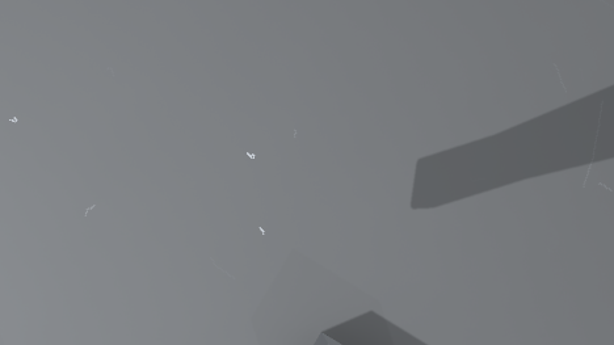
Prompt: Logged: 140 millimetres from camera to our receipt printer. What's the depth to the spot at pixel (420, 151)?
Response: 206 millimetres

